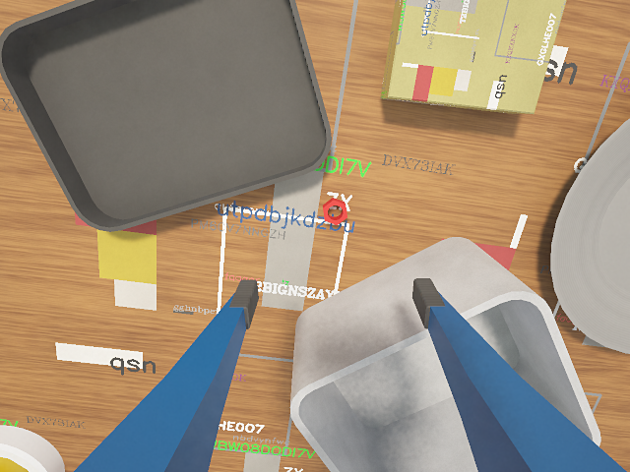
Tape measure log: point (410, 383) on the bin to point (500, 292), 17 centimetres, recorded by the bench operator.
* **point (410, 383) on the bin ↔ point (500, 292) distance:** 17 centimetres
